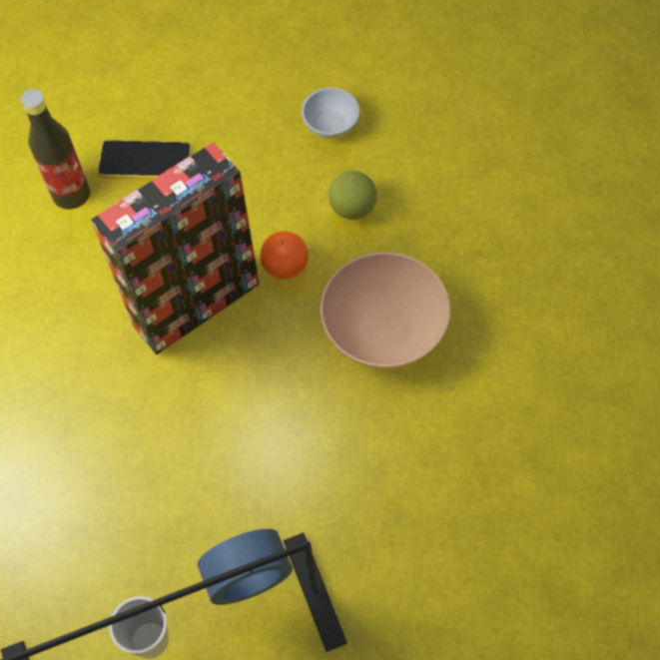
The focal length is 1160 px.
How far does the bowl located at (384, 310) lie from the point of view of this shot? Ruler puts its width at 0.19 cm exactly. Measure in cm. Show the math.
0.19 cm can't be right, so I'll go by the picture.
Actual span ≈ 18.5 cm
Edges: (321, 310), (449, 310)
Apparent span = 449 − 321 = 128 px
Distance from the camera = focal length × actual span ÷ apparent span = 1160 × 18.5 ÷ 128 = 167.7 cm
